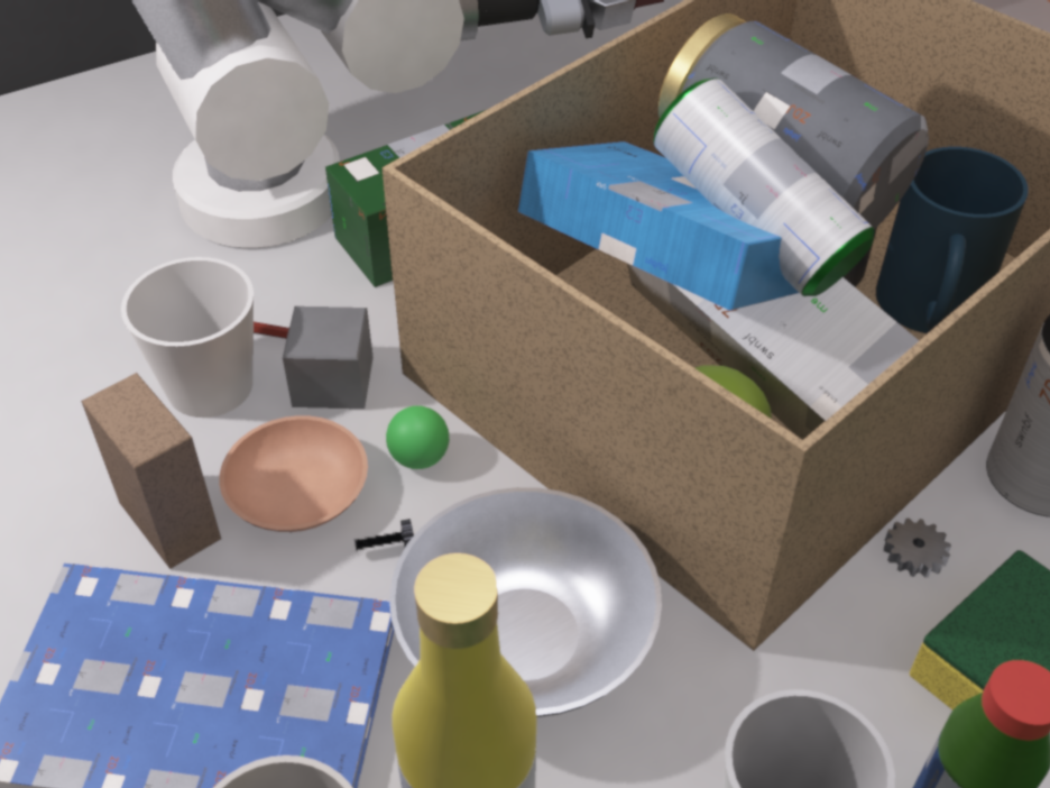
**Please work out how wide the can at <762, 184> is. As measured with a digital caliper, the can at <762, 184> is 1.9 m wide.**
1.9 m can't be right. It looks like about 1.9 in.

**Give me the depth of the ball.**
Roughly 30 in.

